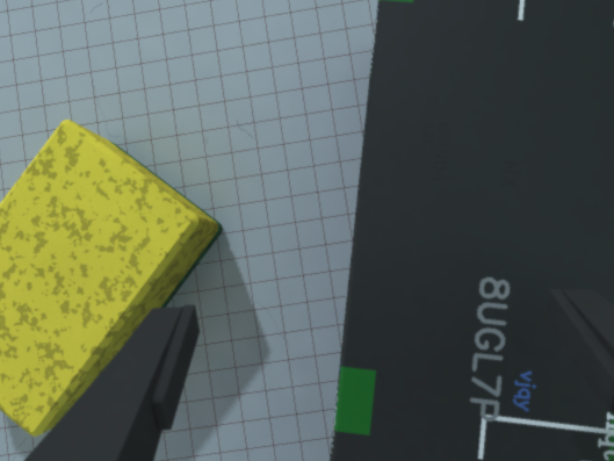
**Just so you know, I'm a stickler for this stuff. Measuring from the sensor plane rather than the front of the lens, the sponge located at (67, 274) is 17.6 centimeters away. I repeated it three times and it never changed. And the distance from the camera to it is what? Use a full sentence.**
The sponge located at (67, 274) is at a depth of 17.6 centimeters.

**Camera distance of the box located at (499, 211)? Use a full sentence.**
The camera sees the box located at (499, 211) at a depth of 13.3 centimeters.

